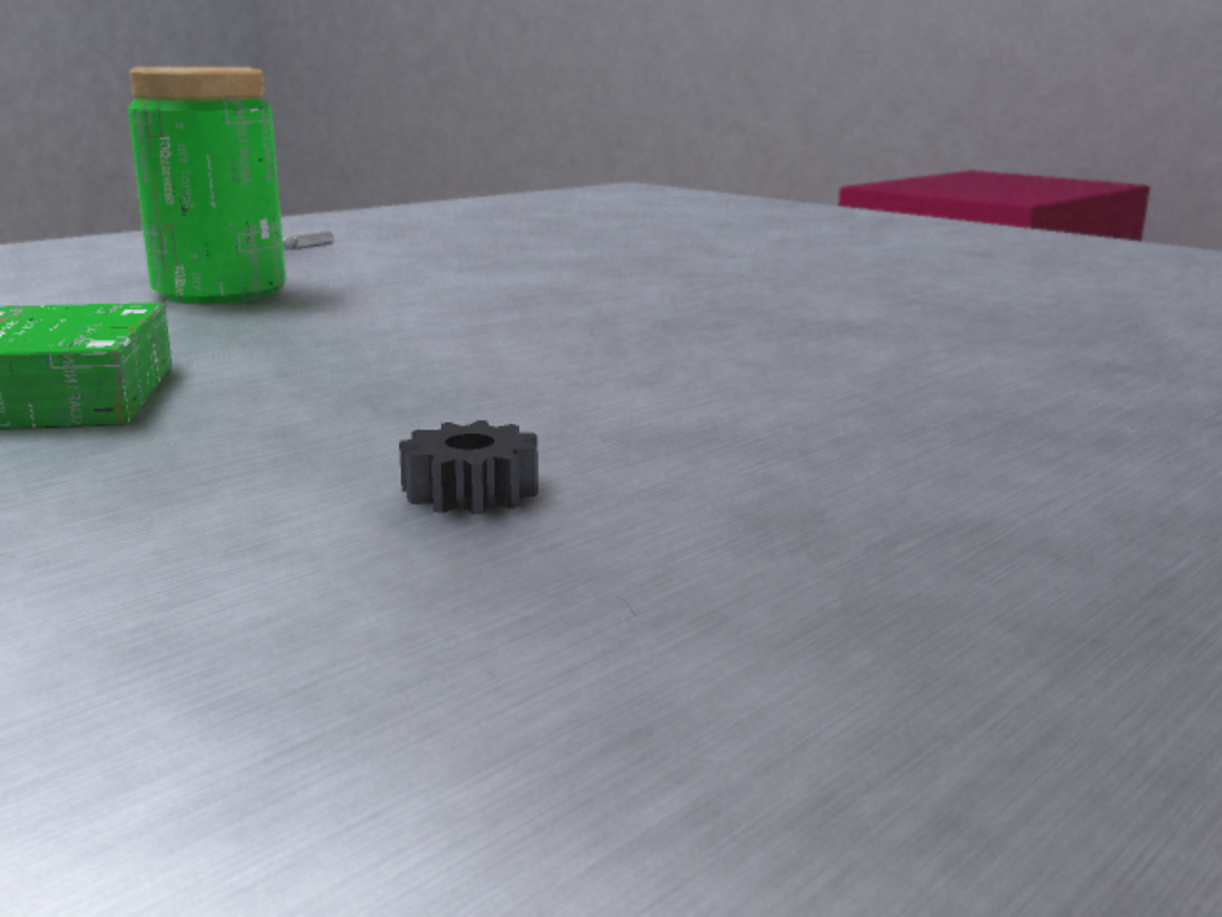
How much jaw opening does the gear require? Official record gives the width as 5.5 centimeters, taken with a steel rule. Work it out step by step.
Actual size = 5.5 cm (as stated)
Answer: 5.5 cm
